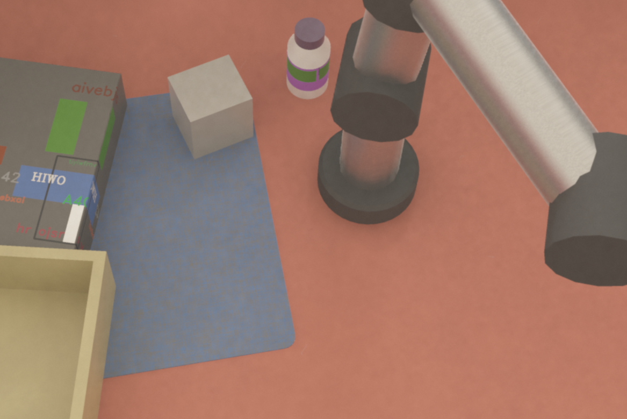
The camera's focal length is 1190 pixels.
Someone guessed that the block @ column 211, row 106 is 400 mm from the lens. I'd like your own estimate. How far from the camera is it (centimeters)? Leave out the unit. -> 114.5
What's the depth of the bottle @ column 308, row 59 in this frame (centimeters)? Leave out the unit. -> 117.9
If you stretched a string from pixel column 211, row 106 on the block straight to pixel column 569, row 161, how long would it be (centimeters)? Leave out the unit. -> 43.3
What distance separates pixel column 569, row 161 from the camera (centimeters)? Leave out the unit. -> 81.7
